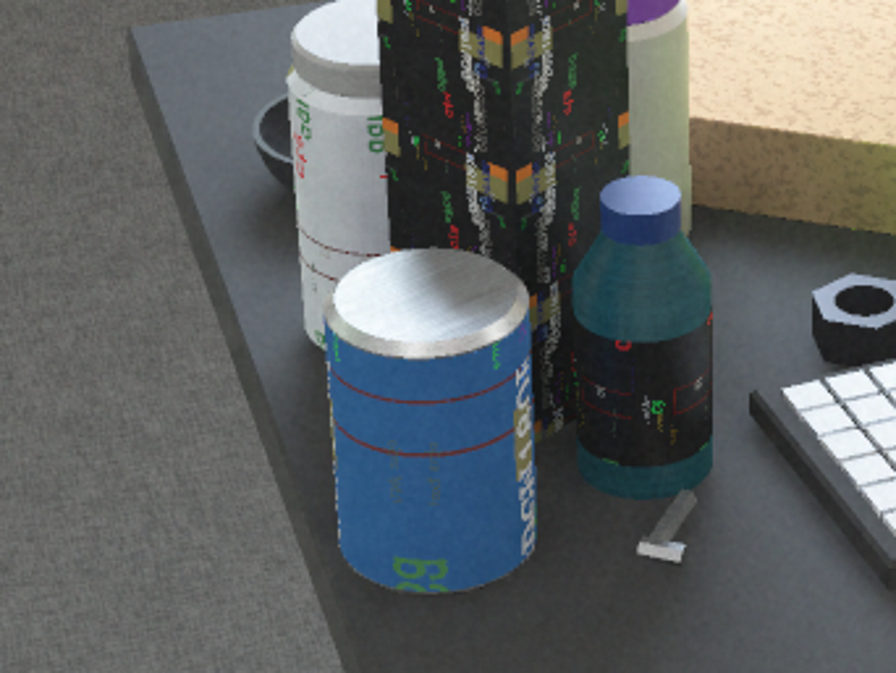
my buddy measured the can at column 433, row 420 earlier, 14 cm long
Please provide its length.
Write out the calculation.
True span ≈ 14.0 cm, as given
Answer: 14.0 cm
